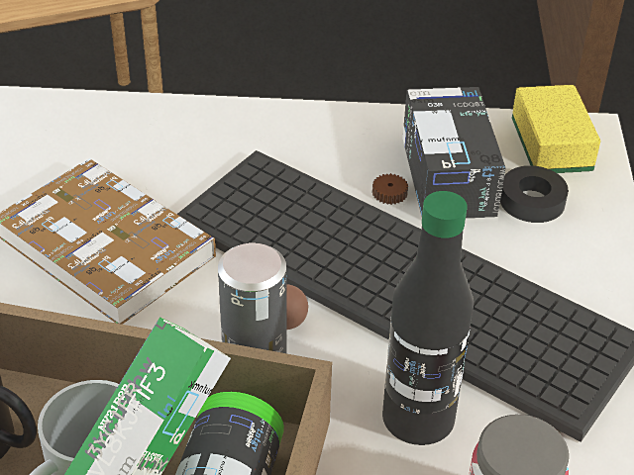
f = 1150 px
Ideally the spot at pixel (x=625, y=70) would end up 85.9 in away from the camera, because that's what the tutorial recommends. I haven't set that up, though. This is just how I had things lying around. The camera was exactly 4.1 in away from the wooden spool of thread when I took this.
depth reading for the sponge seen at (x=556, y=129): 46 in
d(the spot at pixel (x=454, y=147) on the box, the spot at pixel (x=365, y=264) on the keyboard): 6 in
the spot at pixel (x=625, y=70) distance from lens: 109 in
